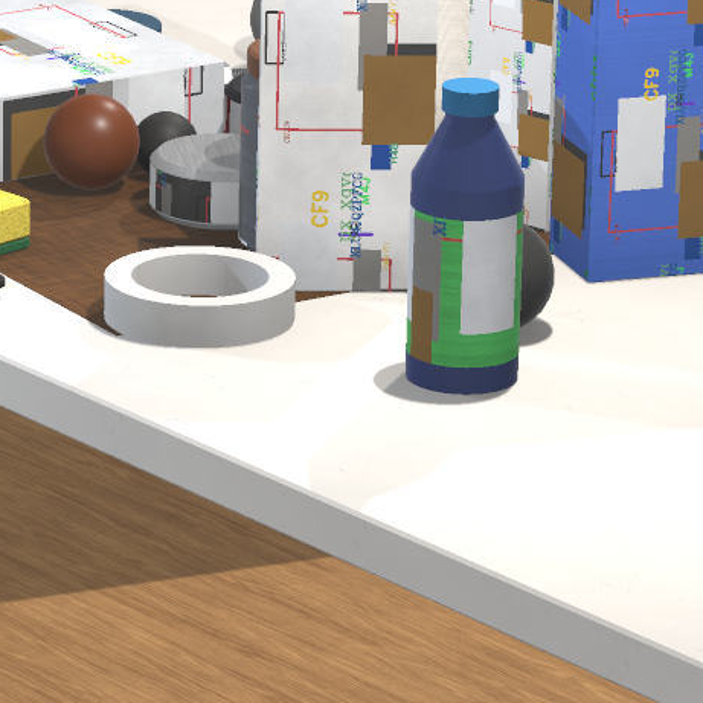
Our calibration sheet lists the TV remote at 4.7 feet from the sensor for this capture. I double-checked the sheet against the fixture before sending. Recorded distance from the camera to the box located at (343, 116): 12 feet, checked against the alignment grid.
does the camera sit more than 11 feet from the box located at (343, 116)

yes

